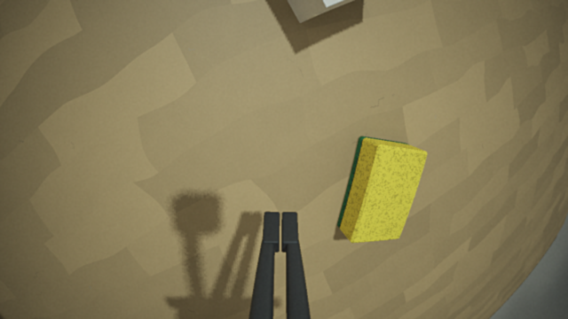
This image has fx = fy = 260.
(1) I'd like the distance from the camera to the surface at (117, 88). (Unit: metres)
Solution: 0.15 m
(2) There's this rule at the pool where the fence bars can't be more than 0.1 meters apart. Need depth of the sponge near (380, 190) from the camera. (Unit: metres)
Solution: 0.192 m
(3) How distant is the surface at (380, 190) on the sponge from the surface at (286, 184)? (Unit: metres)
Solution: 0.075 m
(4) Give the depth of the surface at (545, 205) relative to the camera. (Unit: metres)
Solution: 0.423 m
